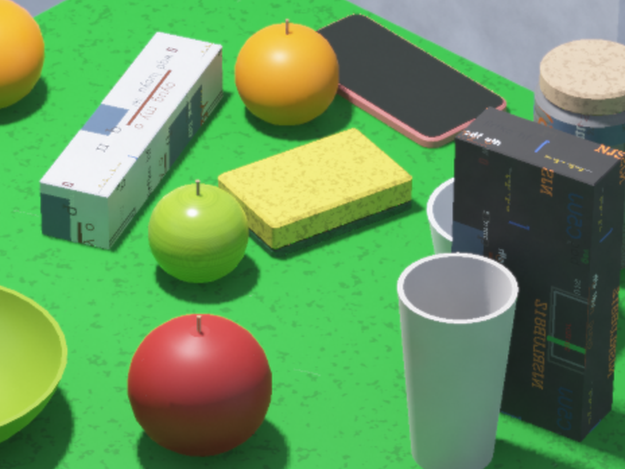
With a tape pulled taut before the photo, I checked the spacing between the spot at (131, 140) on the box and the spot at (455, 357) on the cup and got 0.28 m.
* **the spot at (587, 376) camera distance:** 1.84 m.
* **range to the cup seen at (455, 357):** 1.79 m.
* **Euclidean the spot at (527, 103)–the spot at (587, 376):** 0.28 m.
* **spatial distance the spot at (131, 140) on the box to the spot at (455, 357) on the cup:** 0.28 m.
